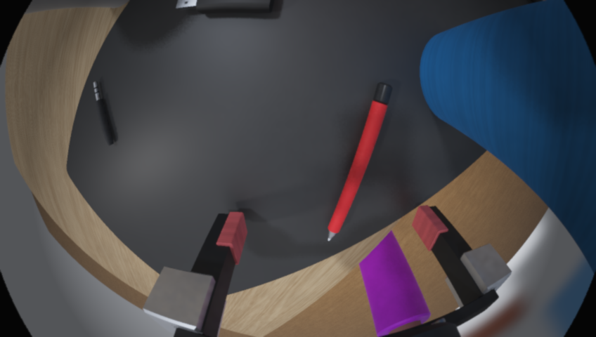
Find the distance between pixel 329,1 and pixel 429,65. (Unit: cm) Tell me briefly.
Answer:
The distance from pixel 329,1 to pixel 429,65 is 5.5 cm.
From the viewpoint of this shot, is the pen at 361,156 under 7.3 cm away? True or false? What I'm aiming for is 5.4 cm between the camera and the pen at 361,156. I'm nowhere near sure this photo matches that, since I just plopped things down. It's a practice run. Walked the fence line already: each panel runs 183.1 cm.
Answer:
false
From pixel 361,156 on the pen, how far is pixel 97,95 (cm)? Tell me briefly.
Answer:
Pixel 361,156 on the pen and pixel 97,95 are 16.9 cm apart.
